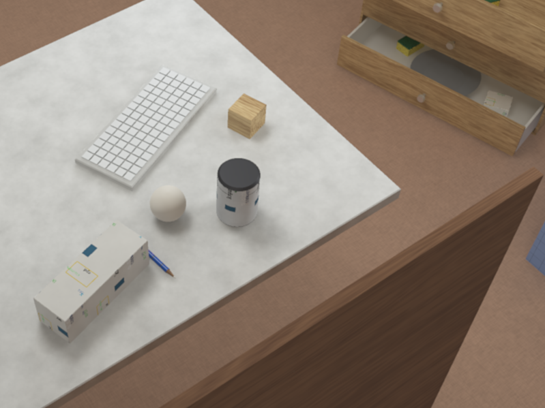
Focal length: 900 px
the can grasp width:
0.07 m
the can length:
0.12 m
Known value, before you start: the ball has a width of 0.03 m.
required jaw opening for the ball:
0.03 m
